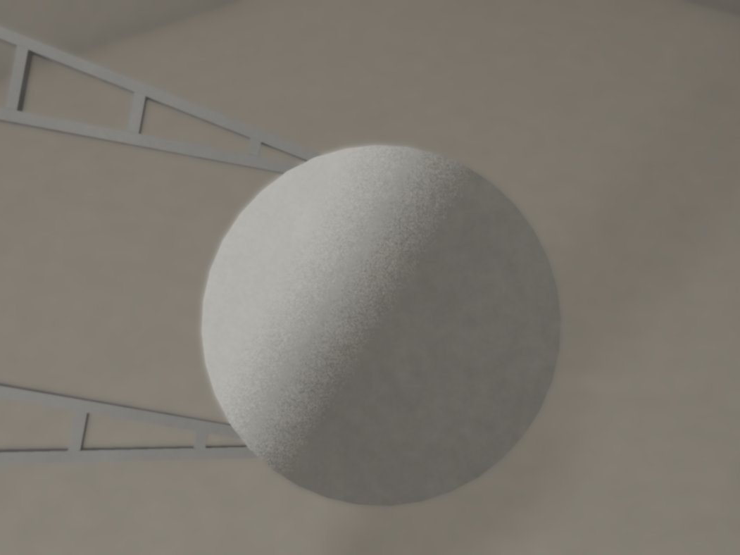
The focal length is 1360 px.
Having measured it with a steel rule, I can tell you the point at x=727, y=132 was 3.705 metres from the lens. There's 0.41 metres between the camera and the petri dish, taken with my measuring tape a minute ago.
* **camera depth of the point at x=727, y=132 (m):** 3.705
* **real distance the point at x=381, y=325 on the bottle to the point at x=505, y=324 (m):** 0.025
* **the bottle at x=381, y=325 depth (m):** 0.271
